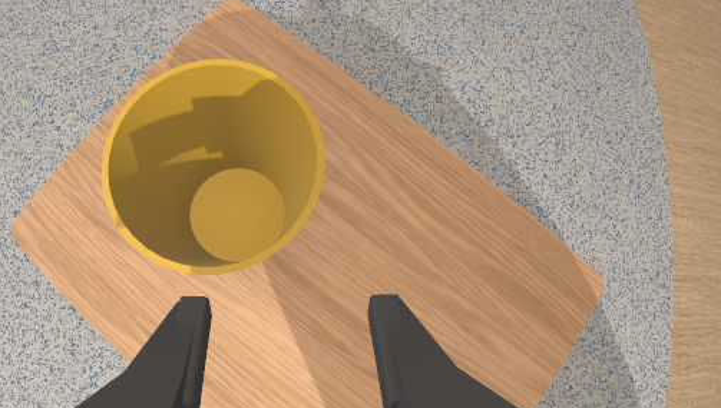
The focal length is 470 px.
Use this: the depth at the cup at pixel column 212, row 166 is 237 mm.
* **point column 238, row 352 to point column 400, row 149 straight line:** 143 mm
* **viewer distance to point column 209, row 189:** 243 mm
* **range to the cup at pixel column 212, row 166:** 237 mm
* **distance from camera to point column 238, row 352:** 229 mm
